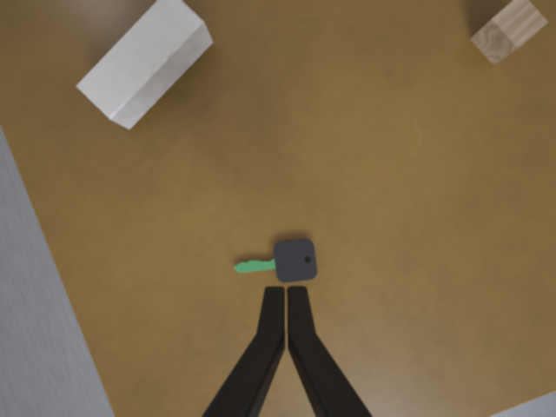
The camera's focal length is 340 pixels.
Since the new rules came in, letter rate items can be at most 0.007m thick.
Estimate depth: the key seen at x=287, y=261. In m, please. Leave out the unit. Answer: 0.204
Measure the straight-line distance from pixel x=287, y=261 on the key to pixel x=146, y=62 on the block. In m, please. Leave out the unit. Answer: 0.139
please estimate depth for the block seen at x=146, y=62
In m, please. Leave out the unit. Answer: 0.186
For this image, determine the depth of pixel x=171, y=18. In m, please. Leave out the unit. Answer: 0.186
